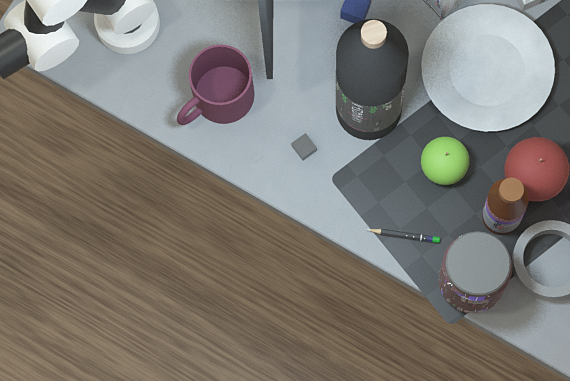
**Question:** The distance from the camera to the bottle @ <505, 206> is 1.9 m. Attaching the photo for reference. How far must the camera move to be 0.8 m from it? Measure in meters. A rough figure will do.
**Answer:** That comes to 1.1 m.

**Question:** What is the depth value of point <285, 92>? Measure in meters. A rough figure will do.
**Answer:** 2 m.

